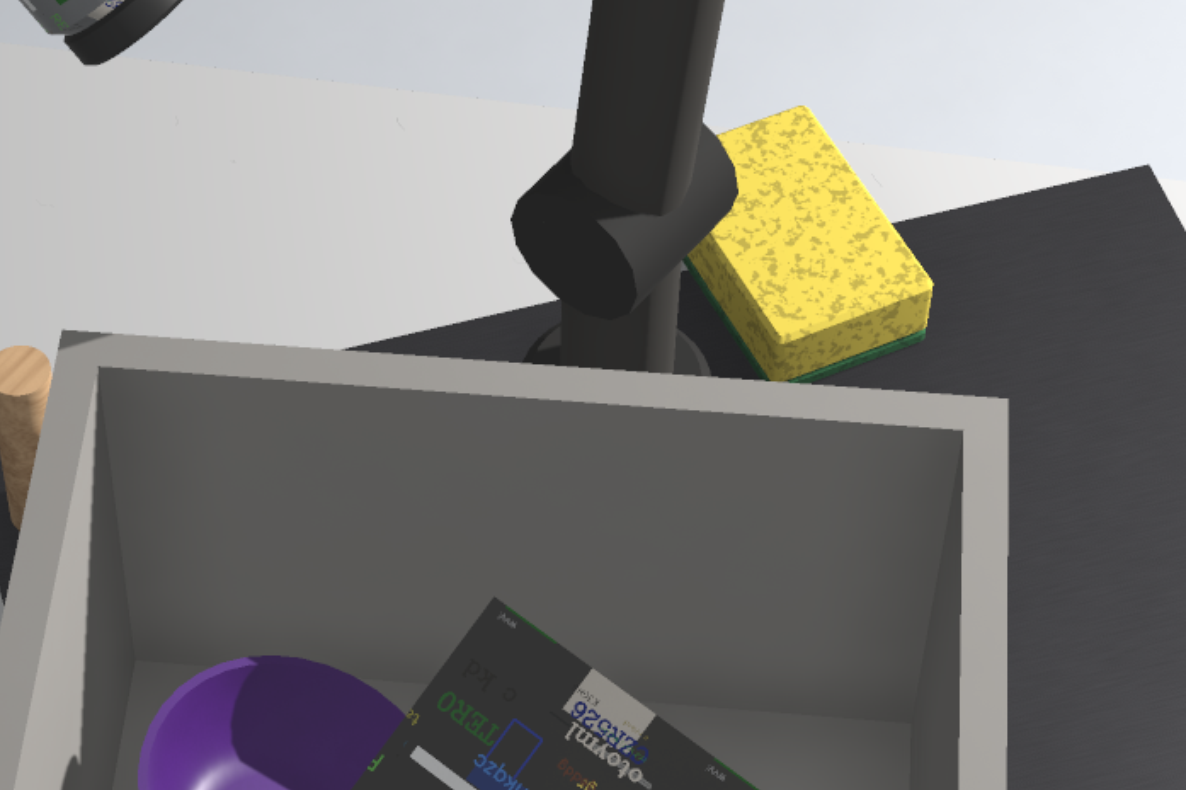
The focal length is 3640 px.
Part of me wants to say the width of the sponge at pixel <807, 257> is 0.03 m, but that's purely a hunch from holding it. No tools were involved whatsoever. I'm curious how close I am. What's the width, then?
0.07 m.
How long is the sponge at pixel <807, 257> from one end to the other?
0.11 m.
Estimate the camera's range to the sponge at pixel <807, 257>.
1.35 m.
